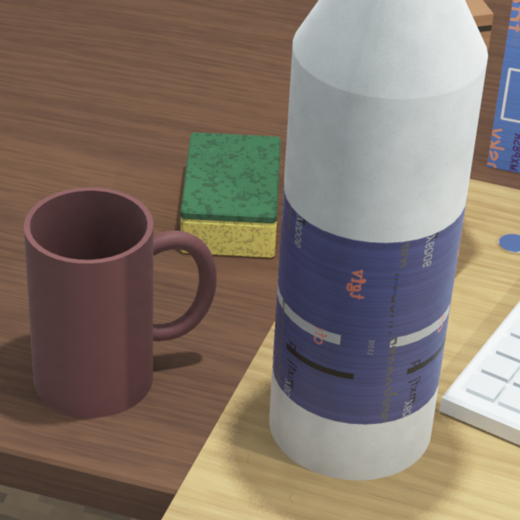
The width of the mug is 4.1 inches.
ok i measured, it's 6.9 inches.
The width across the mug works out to 6.9 inches.
